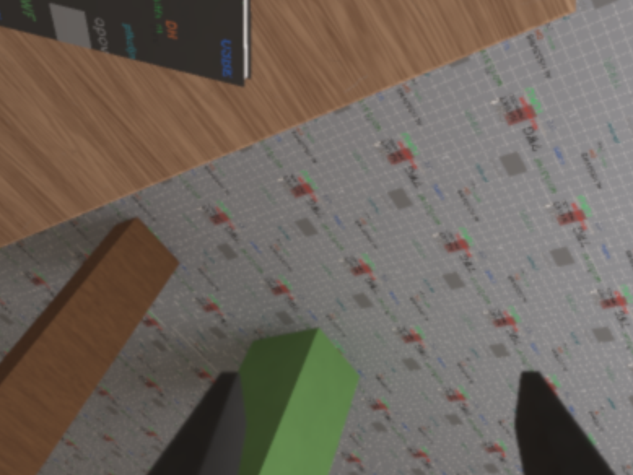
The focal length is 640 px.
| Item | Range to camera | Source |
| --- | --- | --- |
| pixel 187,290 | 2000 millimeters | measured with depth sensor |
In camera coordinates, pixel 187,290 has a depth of 2000 millimeters.
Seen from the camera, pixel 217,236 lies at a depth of 1786 millimeters.
